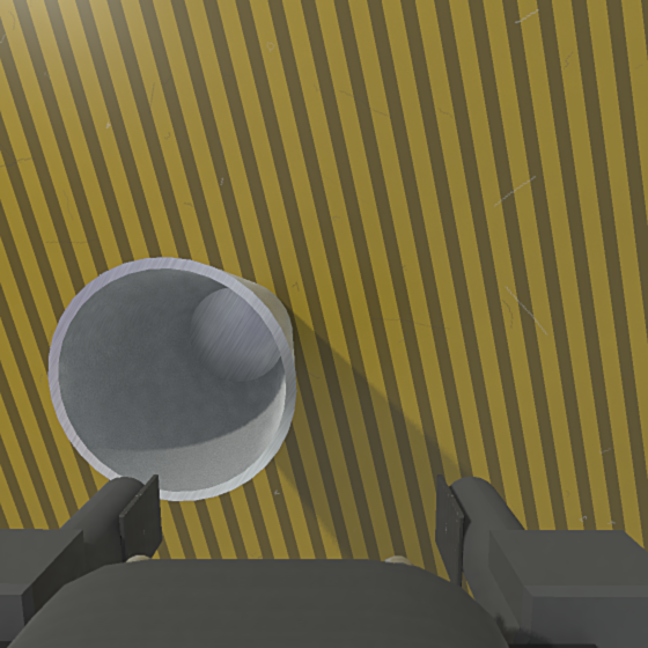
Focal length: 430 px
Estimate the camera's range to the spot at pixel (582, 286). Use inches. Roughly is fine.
approx. 7 inches
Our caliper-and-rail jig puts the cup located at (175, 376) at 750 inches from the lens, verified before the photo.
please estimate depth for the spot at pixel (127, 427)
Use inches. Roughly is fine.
approx. 6 inches
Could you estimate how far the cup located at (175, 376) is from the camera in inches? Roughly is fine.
Roughly 7 inches. The 750 inches figure must have the wrong number or unit.
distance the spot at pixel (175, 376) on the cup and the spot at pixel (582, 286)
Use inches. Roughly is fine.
approx. 7 inches
